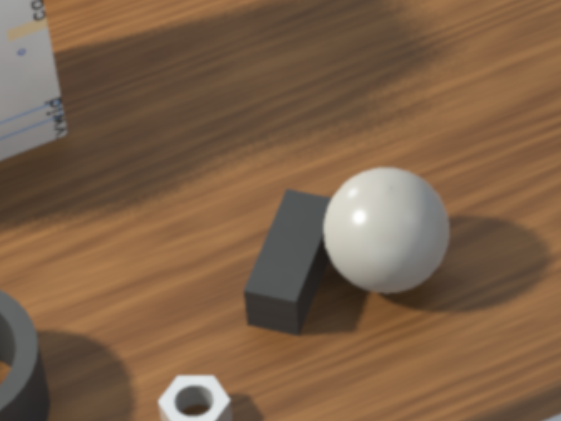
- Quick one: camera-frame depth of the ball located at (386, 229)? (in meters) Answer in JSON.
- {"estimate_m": 1.25}
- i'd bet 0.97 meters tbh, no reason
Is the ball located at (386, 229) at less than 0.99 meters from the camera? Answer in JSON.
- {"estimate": false}
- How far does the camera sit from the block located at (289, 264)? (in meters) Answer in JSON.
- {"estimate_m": 1.28}
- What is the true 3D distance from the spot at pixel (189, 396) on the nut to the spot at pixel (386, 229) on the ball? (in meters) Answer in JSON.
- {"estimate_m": 0.13}
